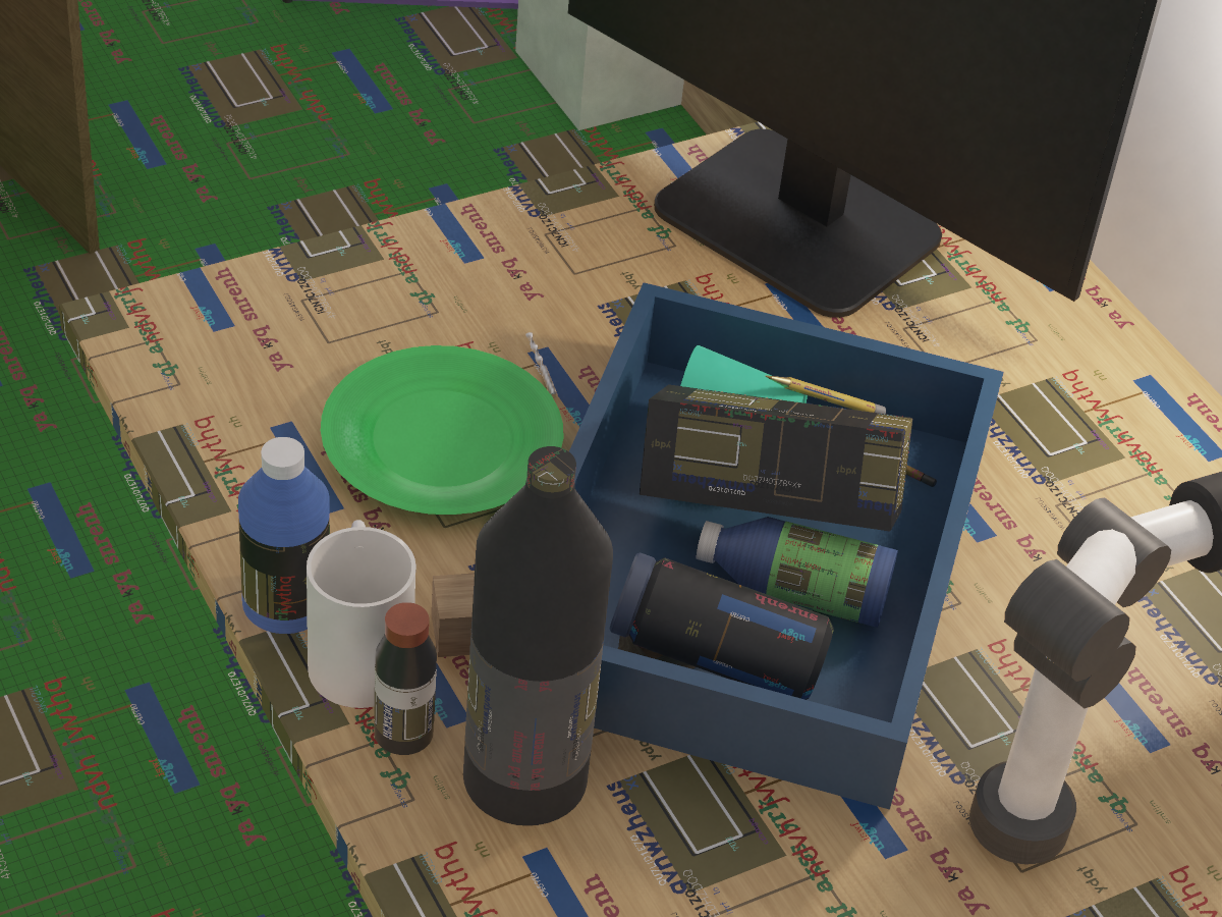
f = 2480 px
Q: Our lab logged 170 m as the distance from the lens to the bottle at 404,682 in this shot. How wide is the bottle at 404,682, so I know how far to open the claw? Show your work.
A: 170 m can't be right, so I'll go by the picture.
Depth: about 170.6 cm
Opposite edges: (374, 677), (434, 679)
Span in the image = sqrt((434 - 374)^2 + (679 - 677)^2) = 60 px
Physical span = depth * span in the image / focal length = 170.6 * 60 / 2480 = 4.1 cm
